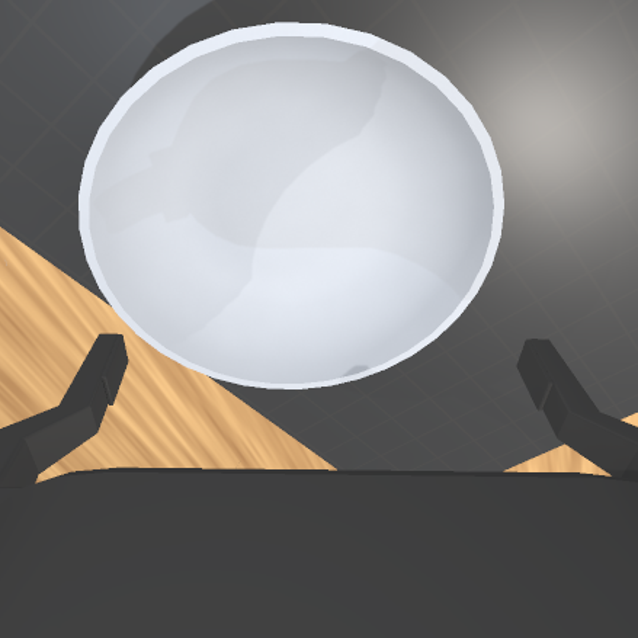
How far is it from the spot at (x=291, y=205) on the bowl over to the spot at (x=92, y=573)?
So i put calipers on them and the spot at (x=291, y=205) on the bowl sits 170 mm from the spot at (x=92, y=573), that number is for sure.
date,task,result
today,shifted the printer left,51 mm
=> 170 mm
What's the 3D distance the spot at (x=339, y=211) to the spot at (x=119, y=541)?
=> 170 mm
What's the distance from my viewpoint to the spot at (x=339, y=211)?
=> 231 mm
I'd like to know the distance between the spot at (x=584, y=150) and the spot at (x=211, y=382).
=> 216 mm
